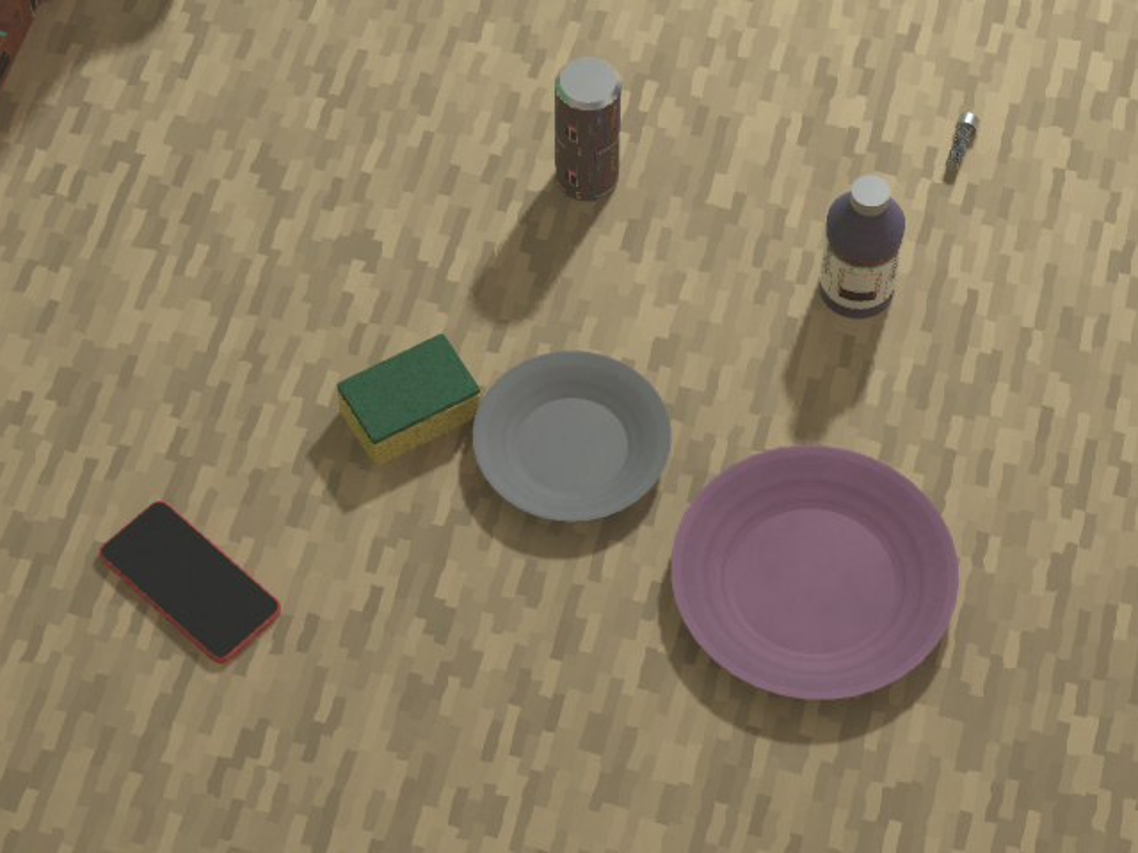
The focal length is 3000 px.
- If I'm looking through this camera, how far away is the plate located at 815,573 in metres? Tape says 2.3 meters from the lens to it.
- 2.3 meters
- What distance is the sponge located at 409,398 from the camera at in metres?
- about 2.32 meters
